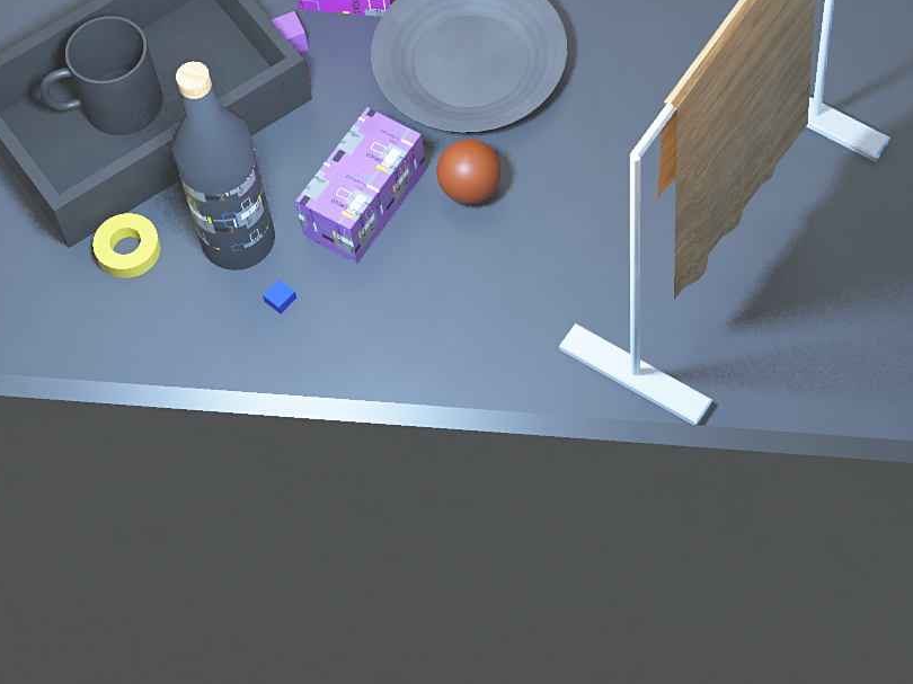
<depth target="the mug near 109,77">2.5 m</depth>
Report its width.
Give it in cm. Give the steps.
Depth = 250.0 cm (your figure)
Edge pixels: (66, 52), (161, 98)
Size in pixels = √((161 − 66)² + (98 − 52)²) = 106 px
Focal length ≈ 2420 px
Physical size = depth × size in pixels / focal length = 250.0 × 106 / 2420 = 11.0 cm
